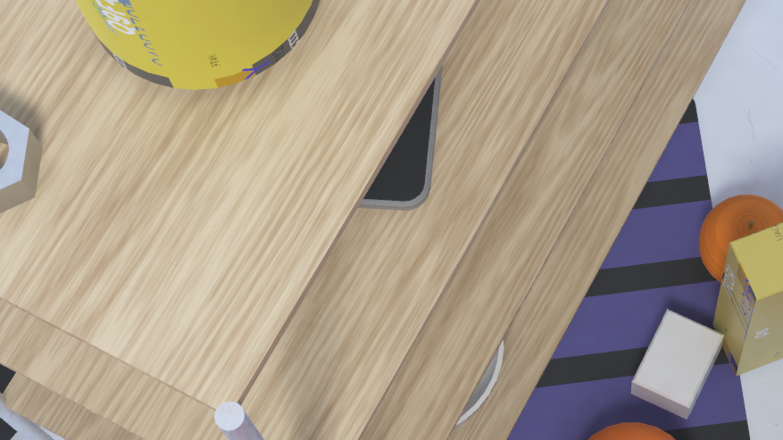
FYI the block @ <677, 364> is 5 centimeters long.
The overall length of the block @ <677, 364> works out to 5 centimeters.
